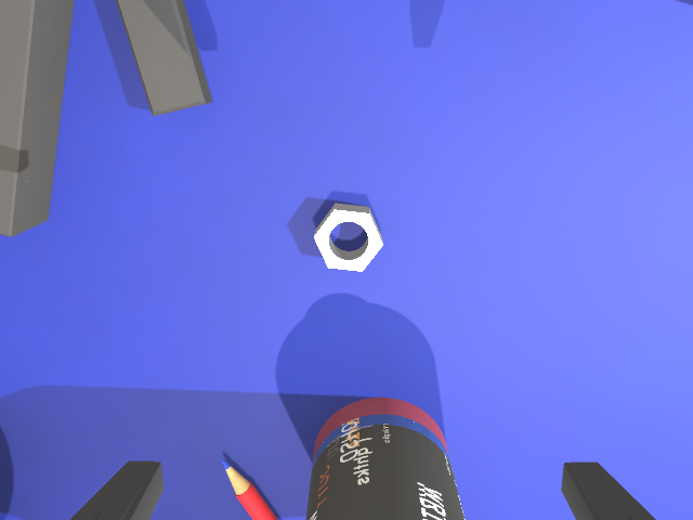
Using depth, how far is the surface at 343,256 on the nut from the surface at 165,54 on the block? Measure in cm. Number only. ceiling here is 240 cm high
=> 10.8
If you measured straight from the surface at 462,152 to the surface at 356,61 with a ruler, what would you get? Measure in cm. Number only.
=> 5.8
